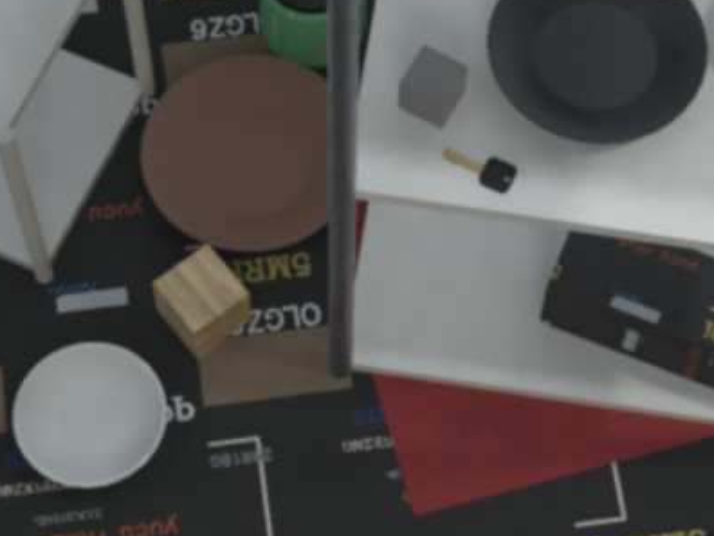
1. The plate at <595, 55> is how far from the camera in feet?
Approx. 5ft.
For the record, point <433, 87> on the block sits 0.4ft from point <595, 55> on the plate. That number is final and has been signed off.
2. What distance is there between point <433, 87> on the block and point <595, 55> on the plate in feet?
0.4ft.
